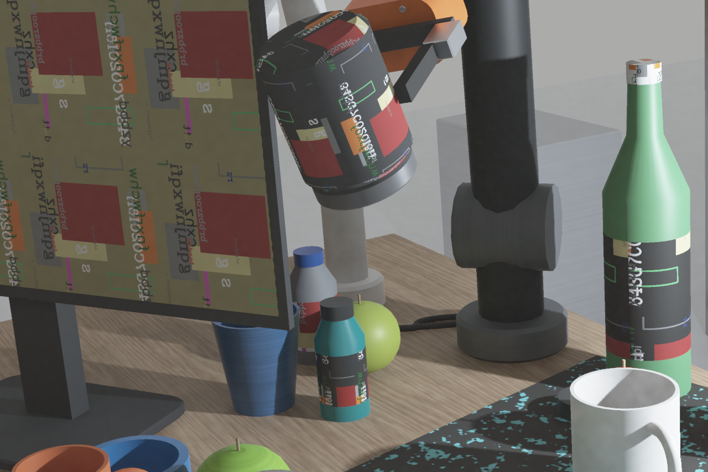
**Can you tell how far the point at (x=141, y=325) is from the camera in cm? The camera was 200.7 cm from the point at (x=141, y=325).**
200.7 cm

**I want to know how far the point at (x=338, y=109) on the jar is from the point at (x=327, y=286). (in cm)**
~67.8 cm

